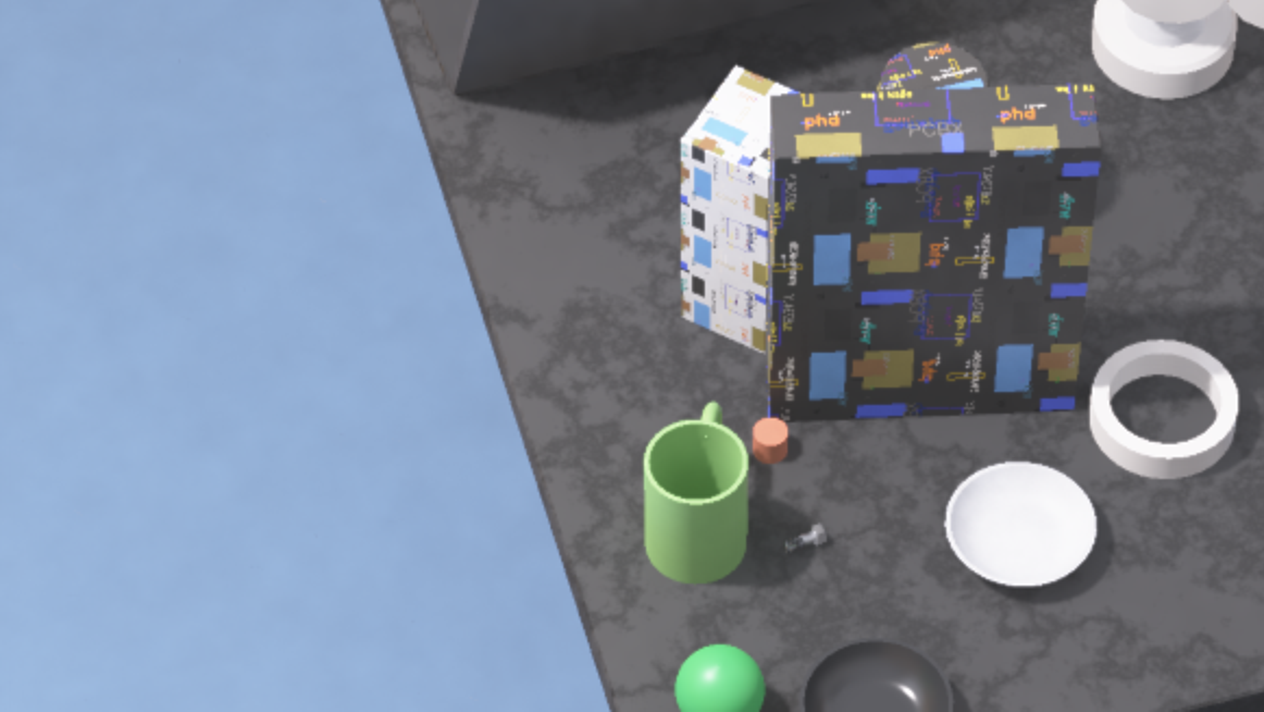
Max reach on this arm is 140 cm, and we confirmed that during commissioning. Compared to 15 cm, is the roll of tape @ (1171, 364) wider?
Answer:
no
